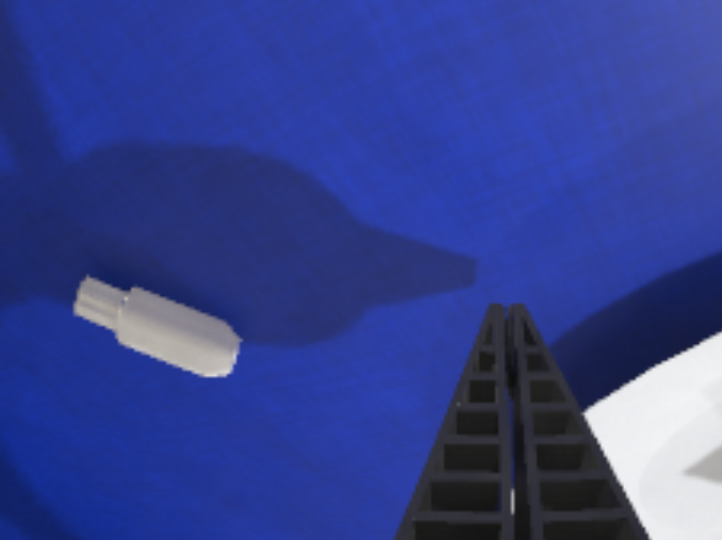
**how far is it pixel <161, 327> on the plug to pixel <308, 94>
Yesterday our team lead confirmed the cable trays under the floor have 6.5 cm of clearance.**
8.4 cm

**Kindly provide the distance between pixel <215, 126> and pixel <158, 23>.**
2.7 cm

